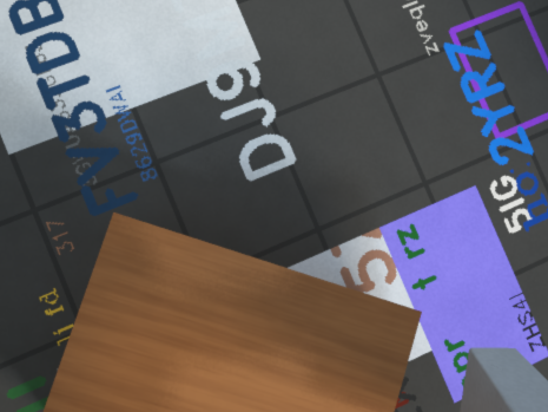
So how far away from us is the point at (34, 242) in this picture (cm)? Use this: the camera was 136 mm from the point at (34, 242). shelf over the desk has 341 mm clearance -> 13.6 cm.
